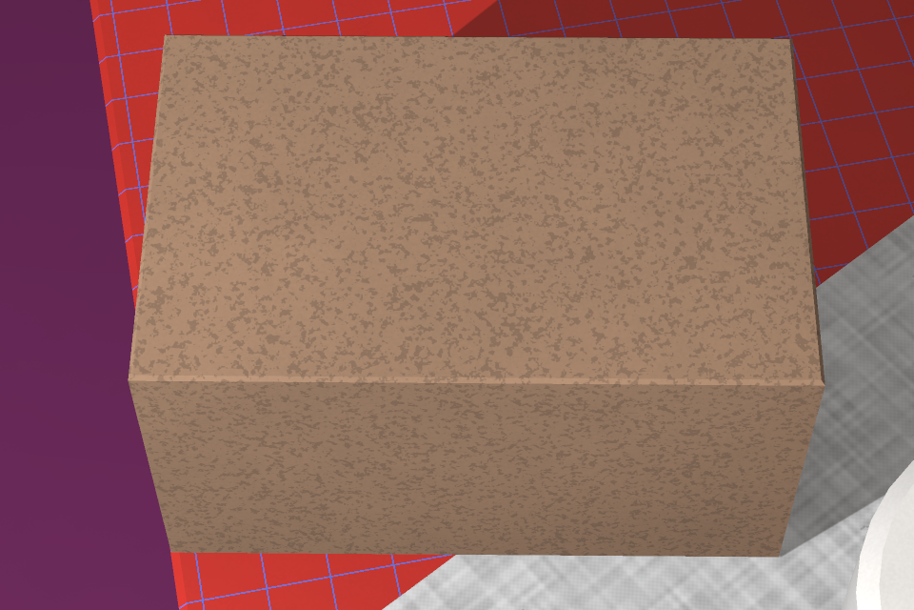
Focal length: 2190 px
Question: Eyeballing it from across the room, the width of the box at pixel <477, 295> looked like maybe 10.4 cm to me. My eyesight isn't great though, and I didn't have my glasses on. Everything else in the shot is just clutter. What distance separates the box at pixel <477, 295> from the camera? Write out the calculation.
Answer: True size ≈ 13.3 cm
Edge pixels: (138, 293), (816, 297)
Size in pixels = √((816 - 138)² + (297 - 293)²) = 678 px
Distance = focal length · true size / size in pixels = 2190 · 13.3 / 678 = 43.0 cm
